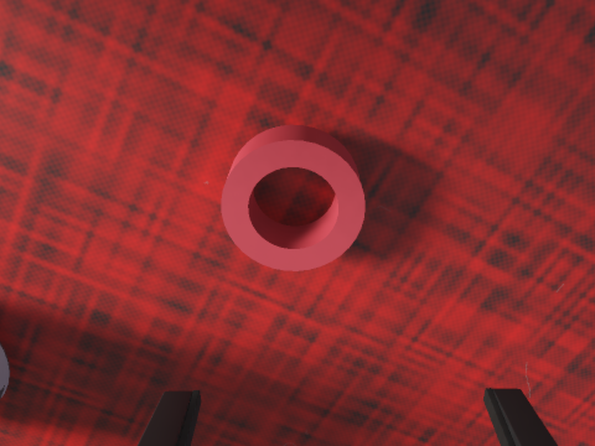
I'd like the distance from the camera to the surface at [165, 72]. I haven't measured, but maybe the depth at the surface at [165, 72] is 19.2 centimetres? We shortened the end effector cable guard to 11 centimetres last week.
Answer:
around 17.9 centimetres
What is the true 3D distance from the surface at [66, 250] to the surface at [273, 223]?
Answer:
around 8.6 centimetres
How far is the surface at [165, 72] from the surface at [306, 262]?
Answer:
around 8.4 centimetres
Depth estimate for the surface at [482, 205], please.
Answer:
around 19.9 centimetres
